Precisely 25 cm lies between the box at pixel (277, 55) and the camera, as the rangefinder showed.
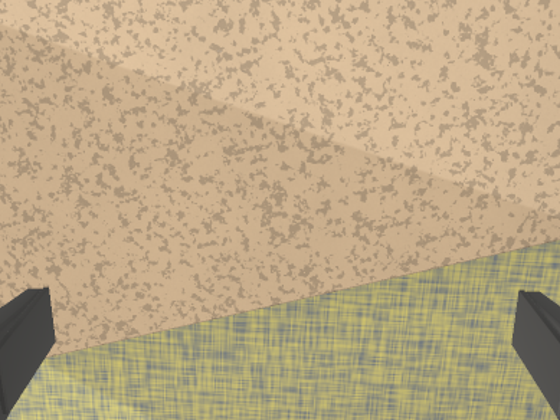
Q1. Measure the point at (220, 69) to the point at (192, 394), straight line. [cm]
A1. 19.7 cm

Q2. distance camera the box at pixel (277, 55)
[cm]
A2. 25 cm

